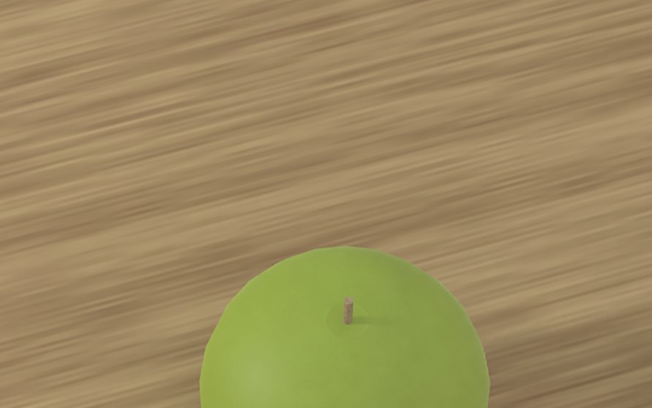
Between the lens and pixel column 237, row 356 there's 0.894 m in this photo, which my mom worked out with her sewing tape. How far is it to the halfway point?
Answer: 0.447 m
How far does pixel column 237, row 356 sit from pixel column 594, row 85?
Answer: 0.212 m
